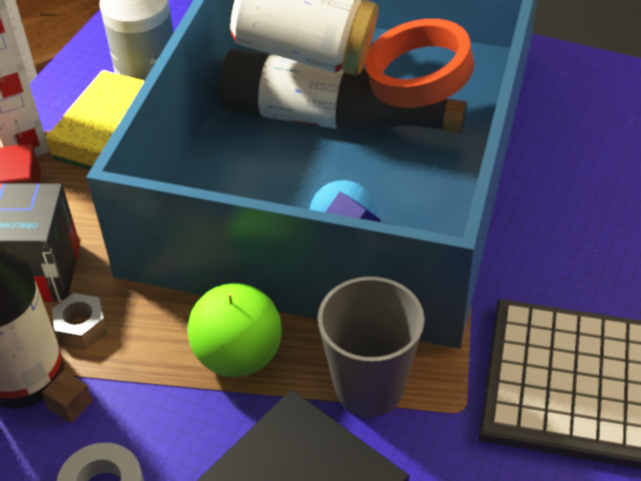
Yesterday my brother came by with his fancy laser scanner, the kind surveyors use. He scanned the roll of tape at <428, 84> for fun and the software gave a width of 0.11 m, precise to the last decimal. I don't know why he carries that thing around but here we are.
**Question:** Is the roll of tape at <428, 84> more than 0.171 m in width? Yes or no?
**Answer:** no

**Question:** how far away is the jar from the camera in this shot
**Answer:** That's 1.04 m.

